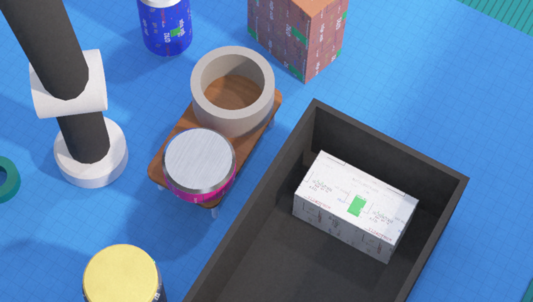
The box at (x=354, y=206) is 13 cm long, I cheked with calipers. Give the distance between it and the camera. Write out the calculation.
Physical size = 13.0 cm (as stated)
Edge pixels: (303, 179), (403, 233)
Size in pixels = sqrt((403 - 303)^2 + (233 - 179)^2) = 114 px
Focal length: about 980 px
Distance = focal length * physical size / size in pixels = 980 * 13.0 / 114 = 111.8 cm
